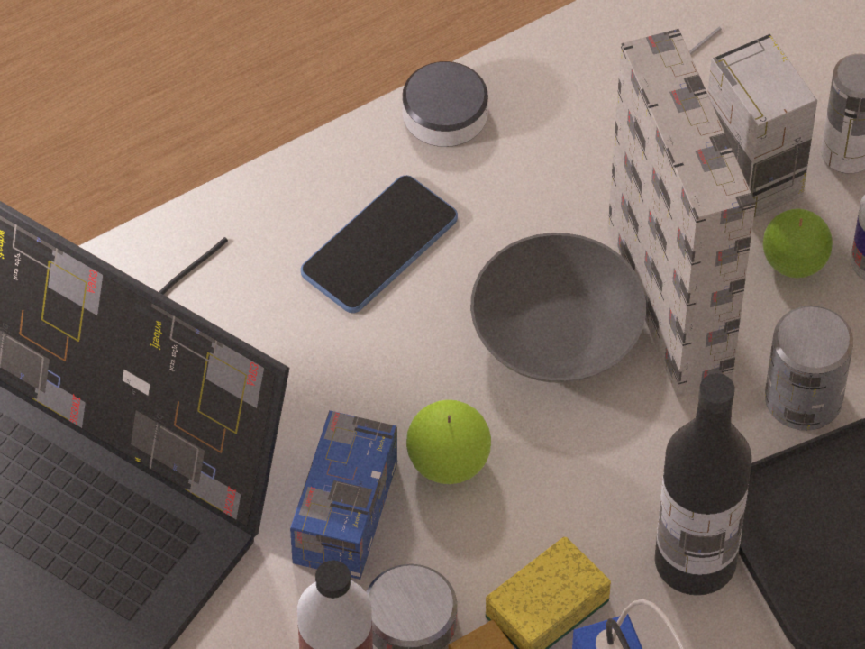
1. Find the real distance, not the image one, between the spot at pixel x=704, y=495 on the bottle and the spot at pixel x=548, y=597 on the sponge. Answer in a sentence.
The segment joining the spot at pixel x=704, y=495 on the bottle and the spot at pixel x=548, y=597 on the sponge has a length of 0.2m.
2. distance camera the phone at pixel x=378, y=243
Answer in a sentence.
The distance between the lens and the phone at pixel x=378, y=243 is 3.6m.
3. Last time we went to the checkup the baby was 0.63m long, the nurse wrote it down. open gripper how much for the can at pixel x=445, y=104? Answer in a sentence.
The true width of the can at pixel x=445, y=104 is 0.08m.
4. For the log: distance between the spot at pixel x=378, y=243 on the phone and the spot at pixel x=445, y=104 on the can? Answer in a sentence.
The straight-line distance between the spot at pixel x=378, y=243 on the phone and the spot at pixel x=445, y=104 on the can is 0.16m.
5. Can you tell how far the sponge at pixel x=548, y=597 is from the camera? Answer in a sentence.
The depth at the sponge at pixel x=548, y=597 is 3.36m.
